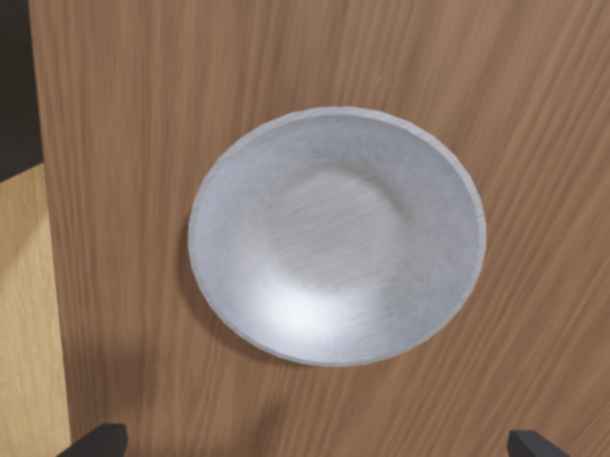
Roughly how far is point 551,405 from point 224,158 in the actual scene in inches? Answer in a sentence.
Taking depth into account, point 551,405 and point 224,158 are 10.3 inches apart.
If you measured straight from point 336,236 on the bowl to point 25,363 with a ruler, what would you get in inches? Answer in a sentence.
The direct distance between point 336,236 on the bowl and point 25,363 works out to 59.2 inches.
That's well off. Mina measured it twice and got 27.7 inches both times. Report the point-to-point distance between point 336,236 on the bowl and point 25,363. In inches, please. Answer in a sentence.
The Euclidean distance from point 336,236 on the bowl to point 25,363 measures 27.7 inches.
